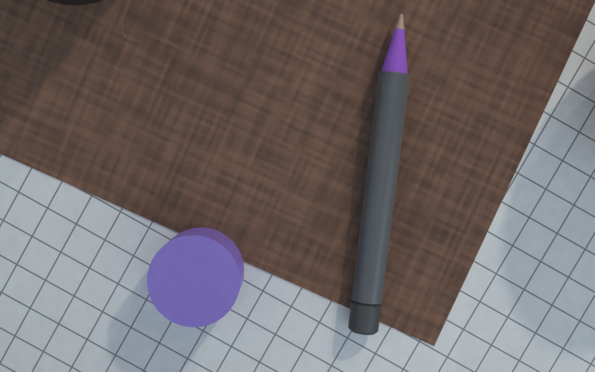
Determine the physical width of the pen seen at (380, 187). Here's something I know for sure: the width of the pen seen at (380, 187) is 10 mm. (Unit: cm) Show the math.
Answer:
True size = 1.0 cm (your figure)
No estimate is needed, so the answer is 1.0 cm.
